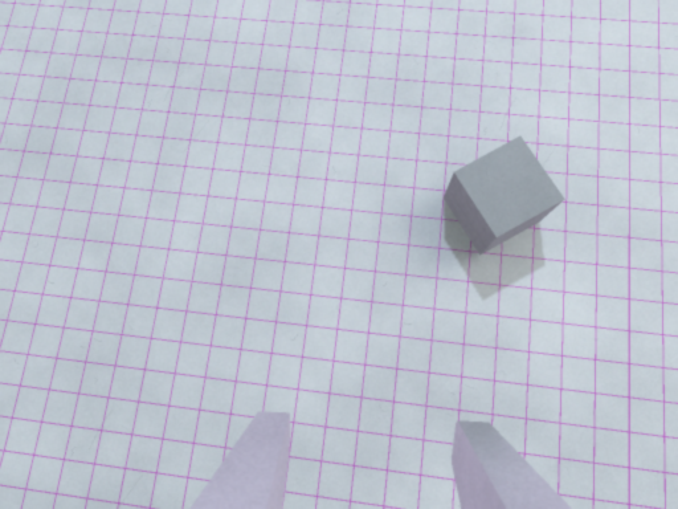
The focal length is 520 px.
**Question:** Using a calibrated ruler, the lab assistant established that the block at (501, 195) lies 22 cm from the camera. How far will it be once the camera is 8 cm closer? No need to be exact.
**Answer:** 14 cm.

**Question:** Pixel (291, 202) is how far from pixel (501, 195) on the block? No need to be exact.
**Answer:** Roughly 10 cm.

